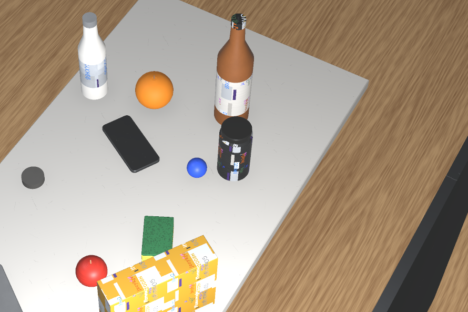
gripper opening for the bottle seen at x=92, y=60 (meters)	0.06
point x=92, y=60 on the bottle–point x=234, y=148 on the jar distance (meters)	0.37
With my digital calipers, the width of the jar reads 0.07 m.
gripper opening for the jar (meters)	0.07
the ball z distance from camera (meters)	2.46
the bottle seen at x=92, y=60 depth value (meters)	2.52
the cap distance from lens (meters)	2.47
